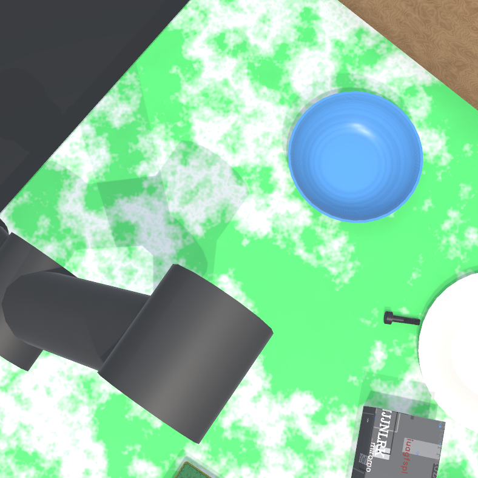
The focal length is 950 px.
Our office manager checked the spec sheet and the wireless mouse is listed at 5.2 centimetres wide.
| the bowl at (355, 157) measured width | 15.9 centimetres |
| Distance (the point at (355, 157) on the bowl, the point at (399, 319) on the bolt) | 20.2 centimetres |
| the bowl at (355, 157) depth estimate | 115.3 centimetres |
